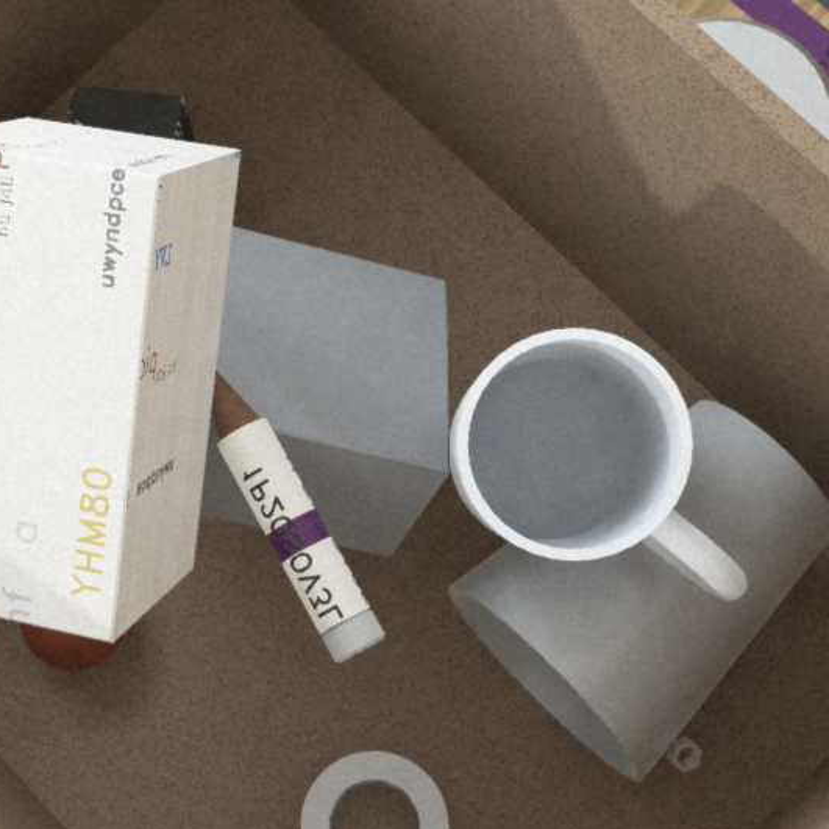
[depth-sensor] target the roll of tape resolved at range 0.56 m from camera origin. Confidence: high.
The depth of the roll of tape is 0.56 m.
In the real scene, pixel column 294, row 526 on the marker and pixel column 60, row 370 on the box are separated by 0.08 m, point to point.
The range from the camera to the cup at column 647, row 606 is 0.51 m.
